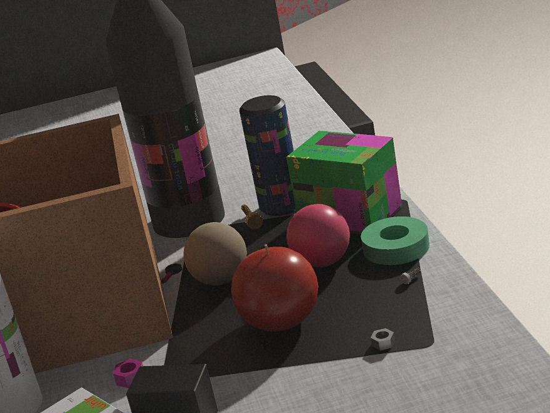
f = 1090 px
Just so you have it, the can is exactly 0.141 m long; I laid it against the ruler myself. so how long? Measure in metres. 0.141 m end to end.
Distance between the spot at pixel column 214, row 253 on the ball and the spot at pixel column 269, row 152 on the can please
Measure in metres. It comes to 0.173 m.
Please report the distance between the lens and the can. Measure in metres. 1.246 m.
